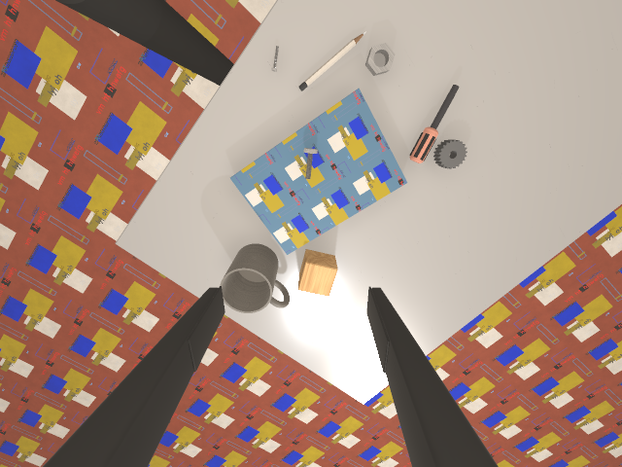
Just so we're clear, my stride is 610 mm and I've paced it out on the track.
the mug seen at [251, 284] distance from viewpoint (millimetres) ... 481
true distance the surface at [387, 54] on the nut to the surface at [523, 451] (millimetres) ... 2655
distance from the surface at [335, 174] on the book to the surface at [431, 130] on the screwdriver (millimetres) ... 149
